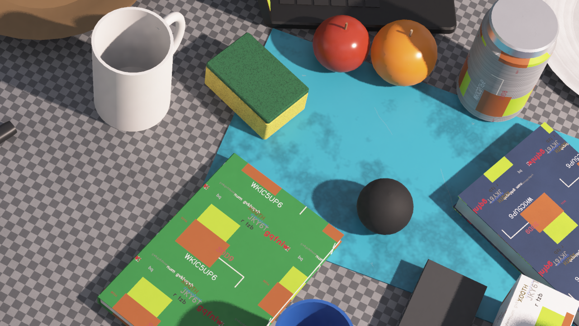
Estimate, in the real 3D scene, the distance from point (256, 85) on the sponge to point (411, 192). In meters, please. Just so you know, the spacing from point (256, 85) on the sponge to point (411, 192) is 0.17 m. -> 0.17 m
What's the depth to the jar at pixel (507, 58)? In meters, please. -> around 1.12 m
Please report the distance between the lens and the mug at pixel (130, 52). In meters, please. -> around 1.17 m
